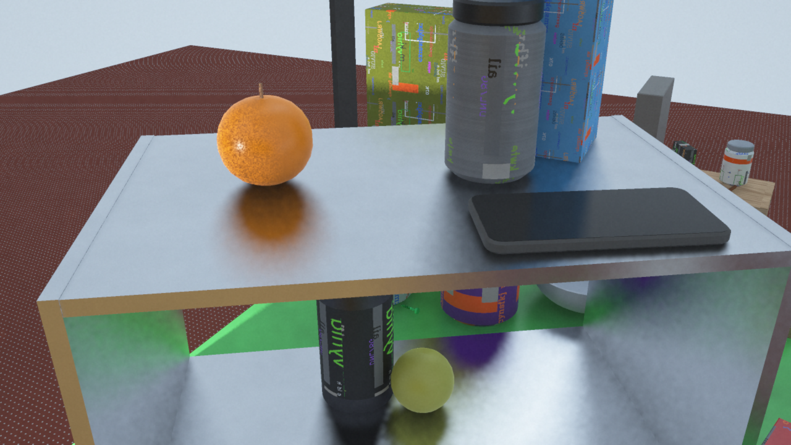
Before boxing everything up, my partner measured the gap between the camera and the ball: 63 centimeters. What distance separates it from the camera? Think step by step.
Depth ~ 63.0 cm (given)
There's nothing to calculate: the depth is 63.0 cm.
